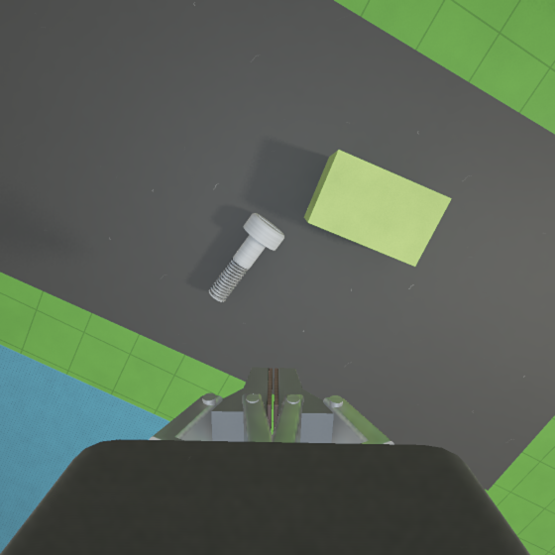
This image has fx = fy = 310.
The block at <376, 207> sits 20.7 centimetres from the camera.
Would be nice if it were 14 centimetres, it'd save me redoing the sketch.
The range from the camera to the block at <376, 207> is 20.7 centimetres.
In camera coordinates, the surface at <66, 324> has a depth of 28.3 centimetres.
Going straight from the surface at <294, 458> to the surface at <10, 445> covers 179.7 centimetres.
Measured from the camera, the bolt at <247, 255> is 23.7 centimetres away.
